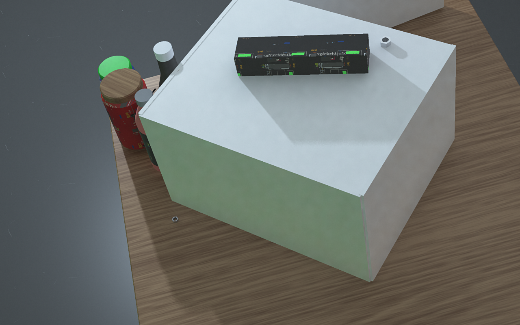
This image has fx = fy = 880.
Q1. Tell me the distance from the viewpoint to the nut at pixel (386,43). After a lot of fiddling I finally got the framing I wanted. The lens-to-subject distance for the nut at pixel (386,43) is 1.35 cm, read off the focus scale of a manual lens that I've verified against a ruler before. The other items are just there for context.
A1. 1.35 cm can't be right. It looks like about 1.35 meters.

